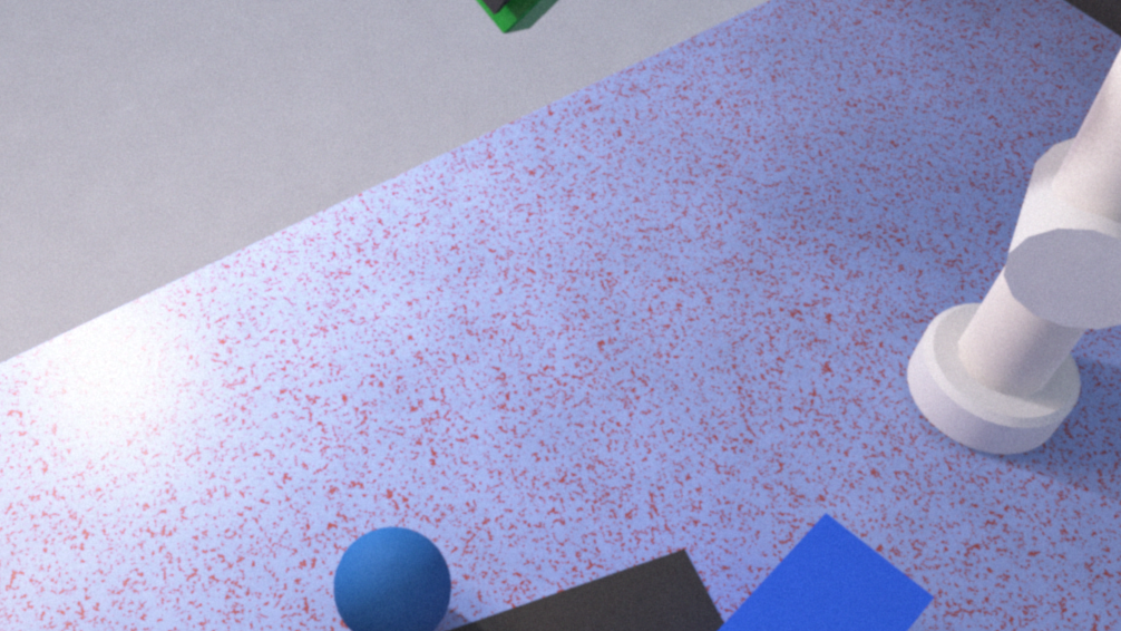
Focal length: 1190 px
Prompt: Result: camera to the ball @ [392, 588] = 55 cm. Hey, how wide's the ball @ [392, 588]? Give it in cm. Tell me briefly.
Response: 5 cm wide.

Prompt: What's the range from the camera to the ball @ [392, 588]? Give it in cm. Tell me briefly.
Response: 55 cm, as you mentioned.

